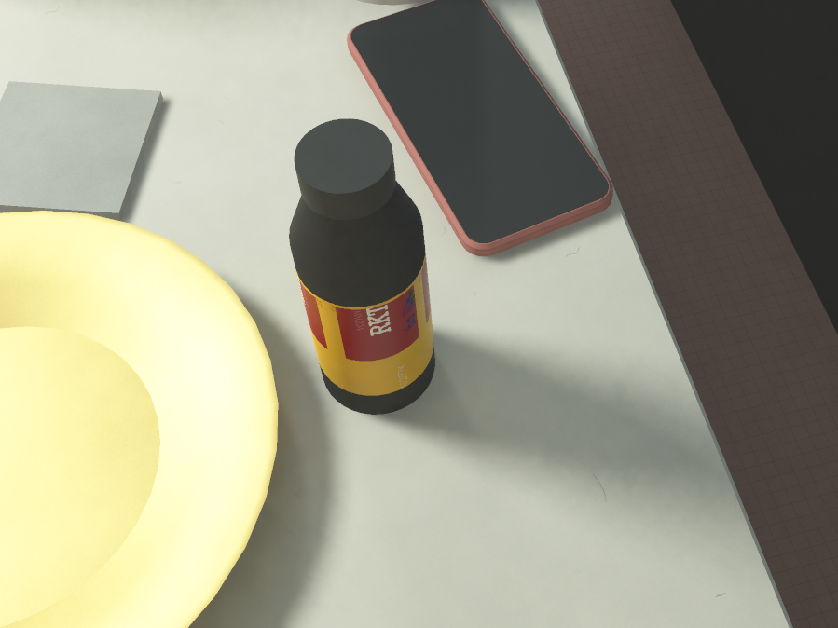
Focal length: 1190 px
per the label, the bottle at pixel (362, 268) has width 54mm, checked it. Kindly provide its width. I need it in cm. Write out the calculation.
Physical size = 5.4 cm (your figure)
There's nothing to calculate: the width is 5.4 cm.
